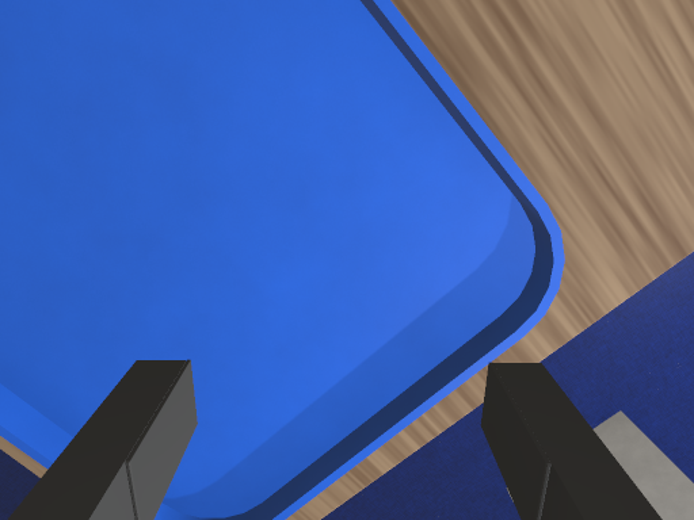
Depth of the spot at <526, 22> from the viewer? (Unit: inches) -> 8.1 in.
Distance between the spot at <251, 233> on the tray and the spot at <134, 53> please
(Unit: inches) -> 3.7 in.
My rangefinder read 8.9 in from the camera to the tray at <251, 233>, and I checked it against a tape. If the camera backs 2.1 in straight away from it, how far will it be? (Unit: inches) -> 11 in.
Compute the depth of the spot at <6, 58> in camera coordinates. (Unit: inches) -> 7.8 in.
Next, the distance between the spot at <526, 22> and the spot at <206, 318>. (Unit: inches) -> 8.2 in.
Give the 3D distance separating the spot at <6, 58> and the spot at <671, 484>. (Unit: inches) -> 55.2 in.
